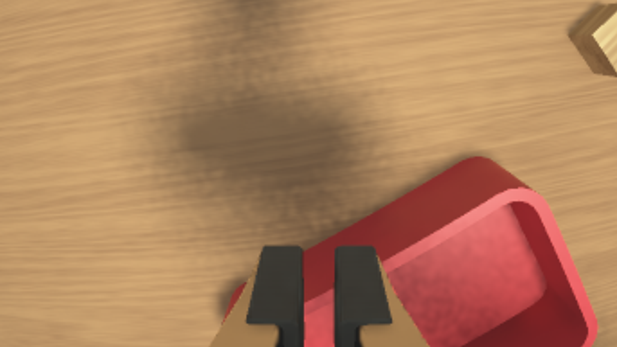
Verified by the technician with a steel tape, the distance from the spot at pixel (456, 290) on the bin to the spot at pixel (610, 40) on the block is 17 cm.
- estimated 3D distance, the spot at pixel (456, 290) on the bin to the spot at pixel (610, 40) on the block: 17 cm
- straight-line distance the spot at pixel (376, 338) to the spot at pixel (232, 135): 20 cm
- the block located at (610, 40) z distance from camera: 21 cm
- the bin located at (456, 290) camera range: 28 cm
